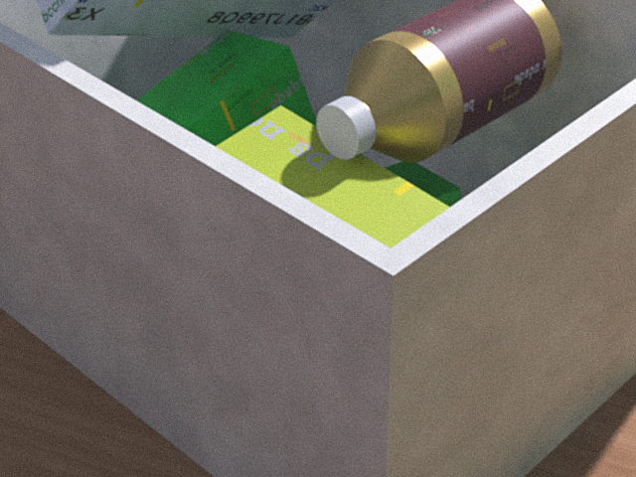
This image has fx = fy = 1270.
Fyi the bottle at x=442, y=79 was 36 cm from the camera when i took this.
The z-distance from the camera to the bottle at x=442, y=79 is 36 cm.
